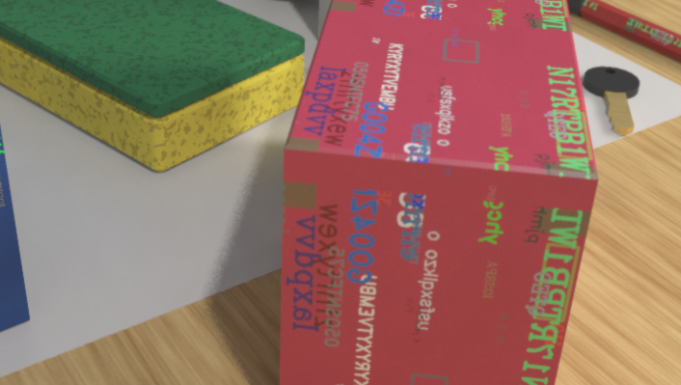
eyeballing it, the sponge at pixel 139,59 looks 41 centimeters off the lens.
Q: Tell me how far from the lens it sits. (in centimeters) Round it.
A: 33 centimeters
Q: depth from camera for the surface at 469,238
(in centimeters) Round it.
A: 20 centimeters
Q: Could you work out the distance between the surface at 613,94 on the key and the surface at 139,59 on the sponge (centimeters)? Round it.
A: 17 centimeters
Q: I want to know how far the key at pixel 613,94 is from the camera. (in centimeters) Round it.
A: 38 centimeters
